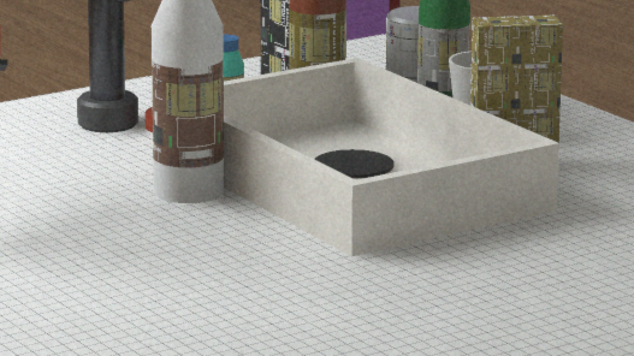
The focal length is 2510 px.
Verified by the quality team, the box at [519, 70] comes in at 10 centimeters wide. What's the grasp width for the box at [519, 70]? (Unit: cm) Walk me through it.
Physical size ≈ 10.0 cm, as given
Answer: 10.0 cm
